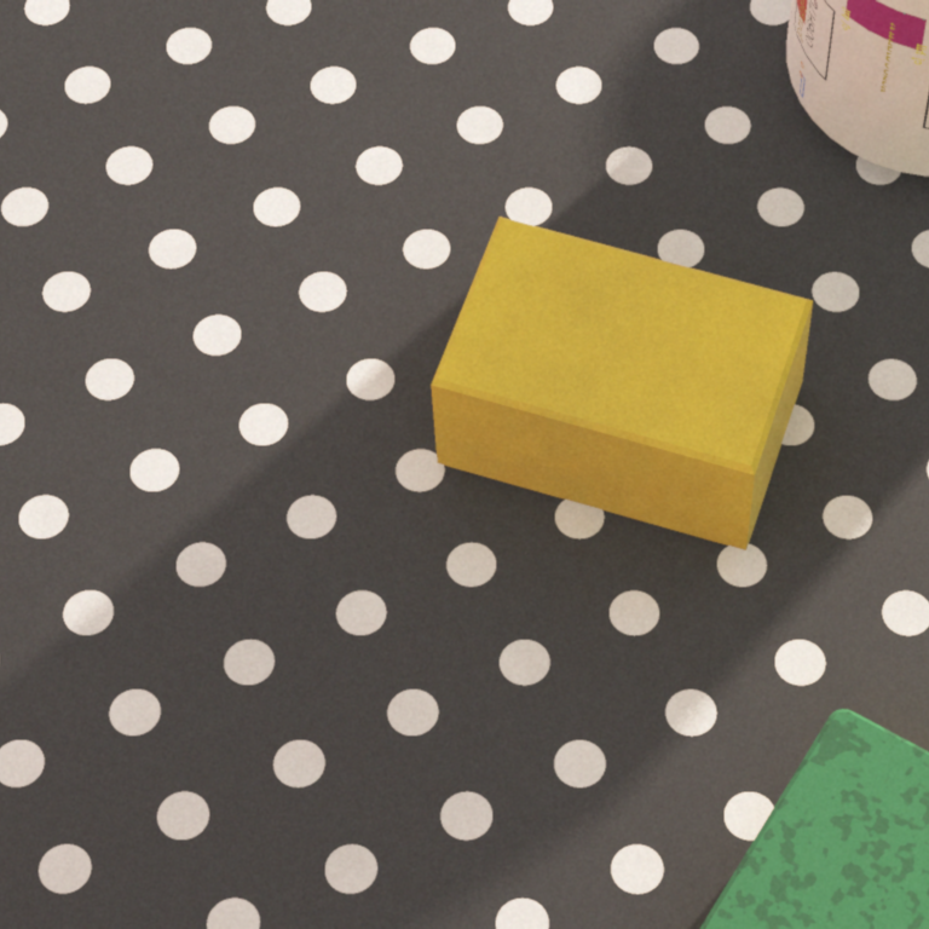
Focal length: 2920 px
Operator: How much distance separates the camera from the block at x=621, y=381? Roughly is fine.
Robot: 0.58 m
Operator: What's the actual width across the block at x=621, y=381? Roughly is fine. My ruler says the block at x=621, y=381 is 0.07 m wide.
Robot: 0.07 m
